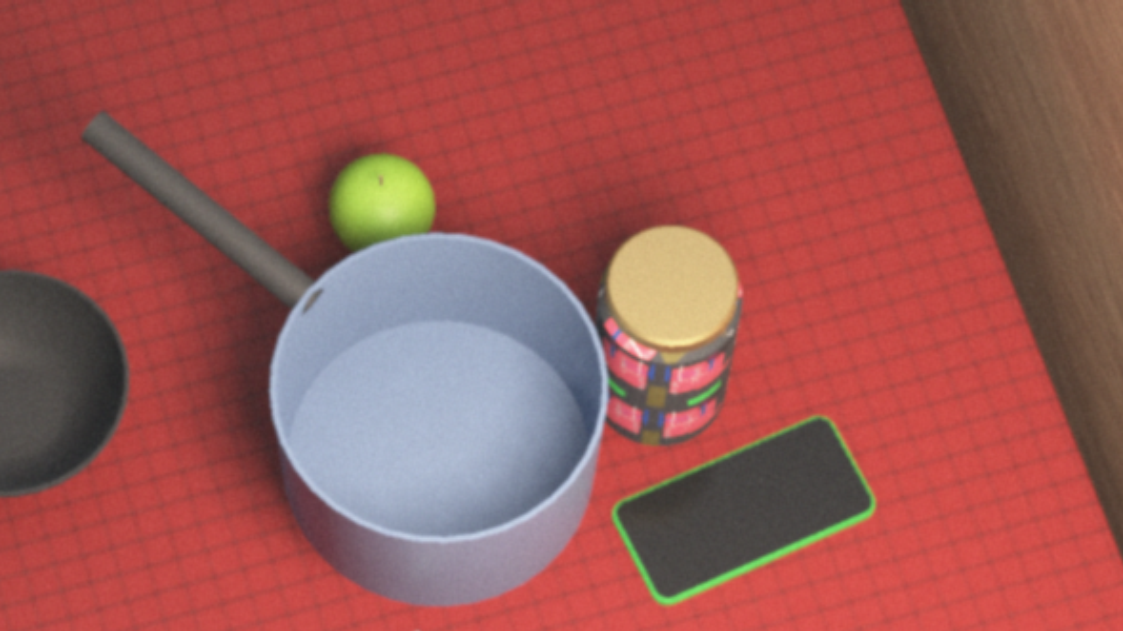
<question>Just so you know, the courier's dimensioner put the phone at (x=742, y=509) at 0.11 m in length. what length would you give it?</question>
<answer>0.11 m.</answer>
